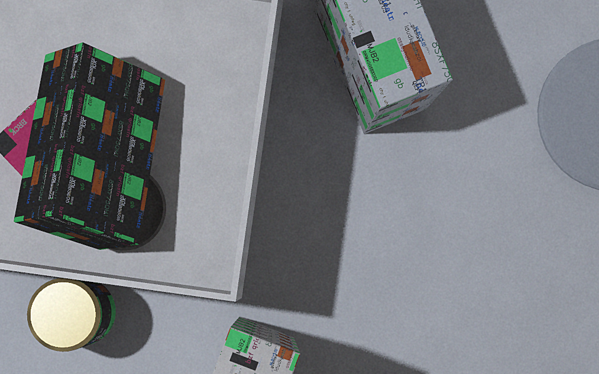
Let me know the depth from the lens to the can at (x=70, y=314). Approximately 115.9 cm.
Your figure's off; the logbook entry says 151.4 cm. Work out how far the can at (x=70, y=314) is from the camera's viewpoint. 151.4 cm.
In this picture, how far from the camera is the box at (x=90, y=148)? Approximately 153.3 cm.
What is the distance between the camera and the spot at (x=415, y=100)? Approximately 151.1 cm.
